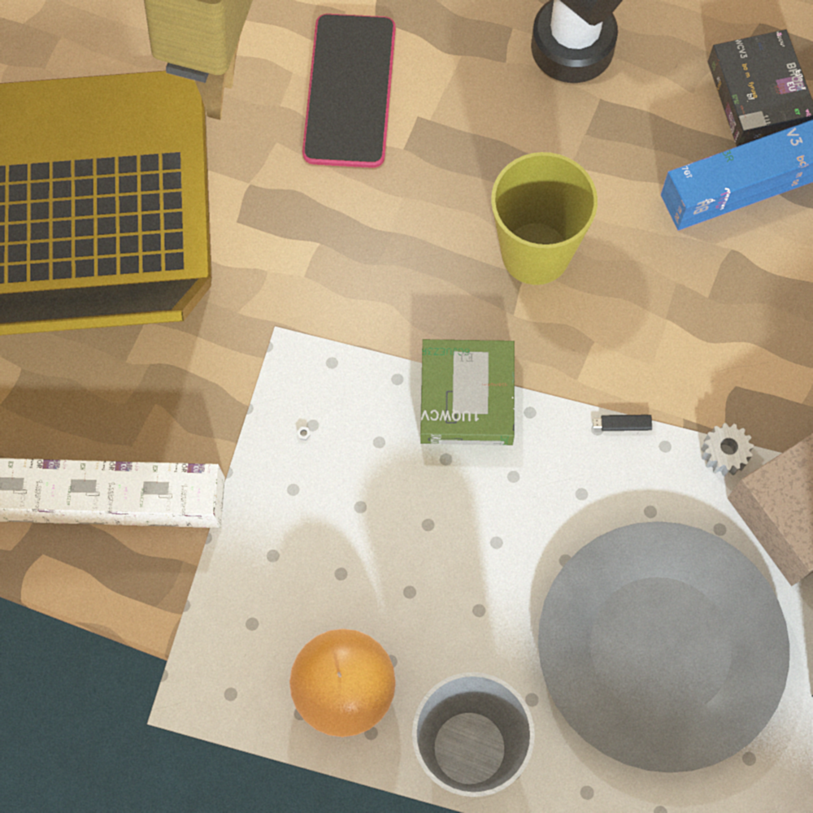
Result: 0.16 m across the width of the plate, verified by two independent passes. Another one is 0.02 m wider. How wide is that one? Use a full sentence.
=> That comes to 0.18 m.
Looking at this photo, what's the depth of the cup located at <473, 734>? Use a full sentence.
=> The z-distance from the camera to the cup located at <473, 734> is 0.93 m.
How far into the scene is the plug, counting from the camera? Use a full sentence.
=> Seen from the camera, the plug lies at a depth of 0.99 m.
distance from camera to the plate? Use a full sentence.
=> The range from the camera to the plate is 0.94 m.
